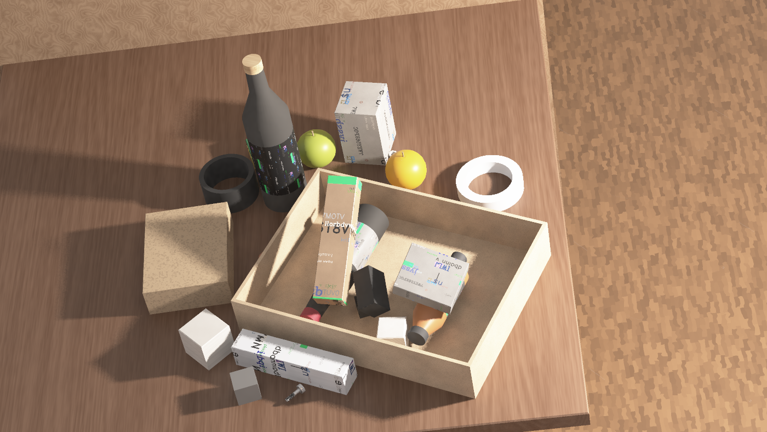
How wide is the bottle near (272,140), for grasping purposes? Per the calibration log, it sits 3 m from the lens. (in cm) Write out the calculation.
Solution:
Depth ≈ 300.0 cm, as given
Edges: (247, 138), (292, 127)
Size in the image = sqrt((292 - 247)^2 + (138 - 127)^2) = 46 px
Focal length ≈ 1870 px
Real size = depth * size in the image / focal length = 300.0 * 46 / 1870 = 7.4 cm
